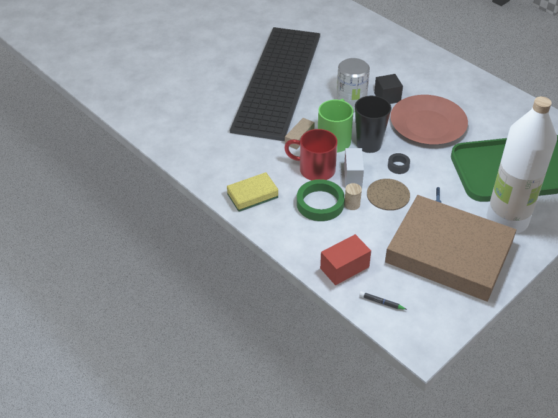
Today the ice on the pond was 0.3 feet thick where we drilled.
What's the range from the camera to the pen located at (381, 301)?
4.8 feet
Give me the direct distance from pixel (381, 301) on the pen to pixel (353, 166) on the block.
1.1 feet
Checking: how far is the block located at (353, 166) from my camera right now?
5.4 feet
